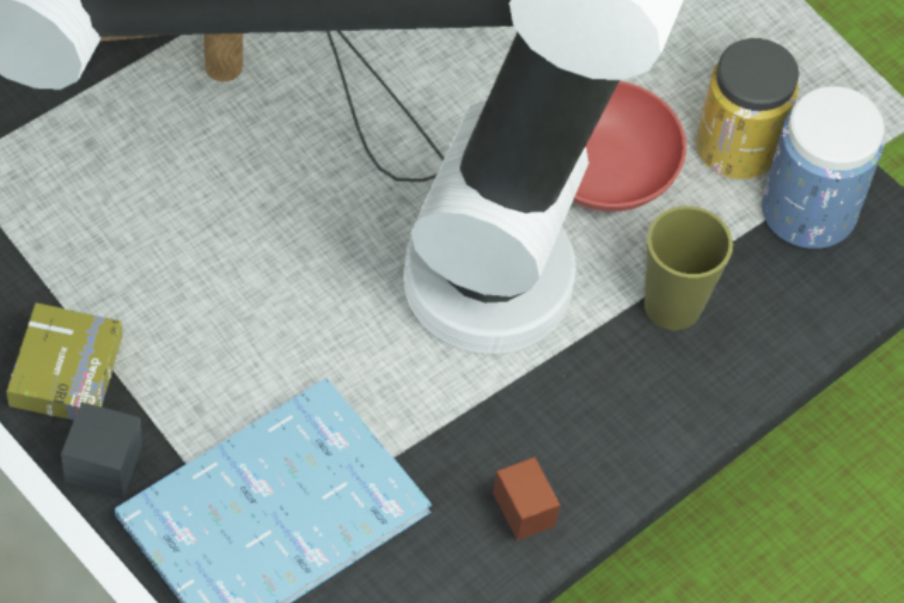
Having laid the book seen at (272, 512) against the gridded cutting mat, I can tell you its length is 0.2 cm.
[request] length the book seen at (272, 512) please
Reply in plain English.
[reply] I think there's been a mix-up: it looks like 0.2 m, not 0.2 cm.
